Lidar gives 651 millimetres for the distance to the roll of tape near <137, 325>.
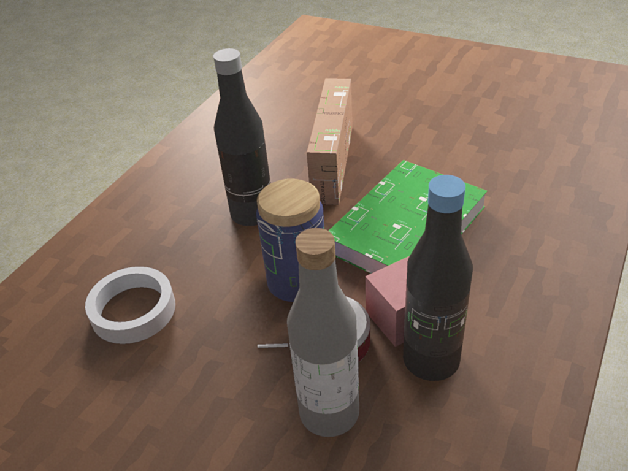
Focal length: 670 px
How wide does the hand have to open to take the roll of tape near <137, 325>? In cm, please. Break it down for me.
Distance = 65.1 cm, as given
Endpoints: (89, 319), (172, 291)
Span in the image = √((172 − 89)² + (319 − 291)²) = 88 px
True span = distance × span in the image / focal length = 65.1 × 88 / 670 = 8.6 cm
